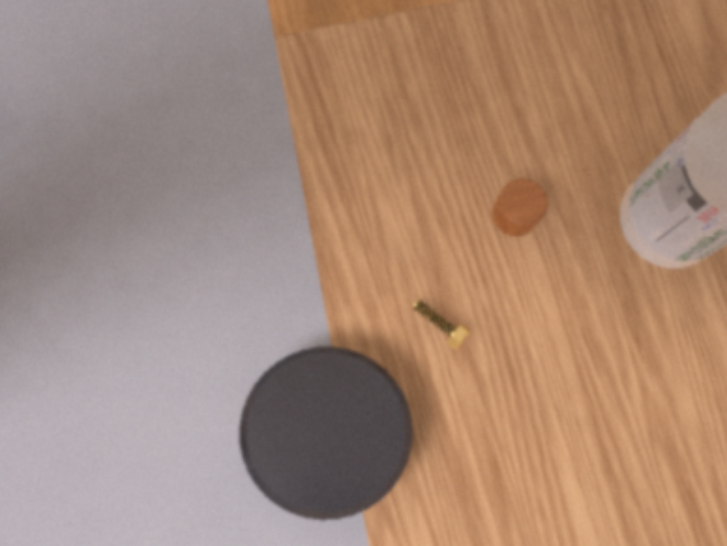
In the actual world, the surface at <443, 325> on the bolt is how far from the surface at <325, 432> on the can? around 4 inches
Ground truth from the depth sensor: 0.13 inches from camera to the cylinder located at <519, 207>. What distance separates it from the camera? It looks closer to 17 inches, so I'd double-check that 0.13 inches.
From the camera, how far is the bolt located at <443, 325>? around 17 inches
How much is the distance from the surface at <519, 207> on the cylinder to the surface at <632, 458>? around 6 inches
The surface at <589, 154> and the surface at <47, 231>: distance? around 12 inches
